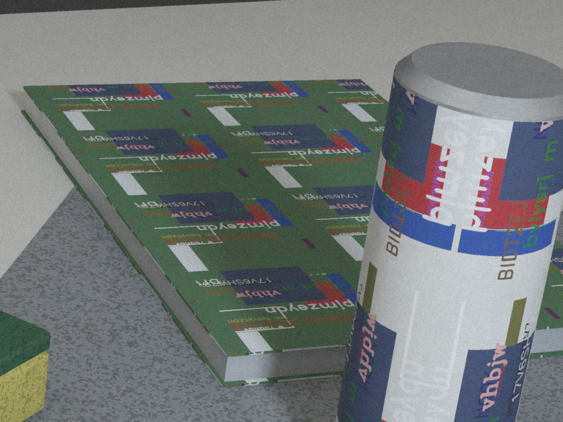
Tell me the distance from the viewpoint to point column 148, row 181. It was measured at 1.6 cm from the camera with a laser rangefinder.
That 1.6 cm doesn't fit this picture. I'd estimate 68.8 cm.
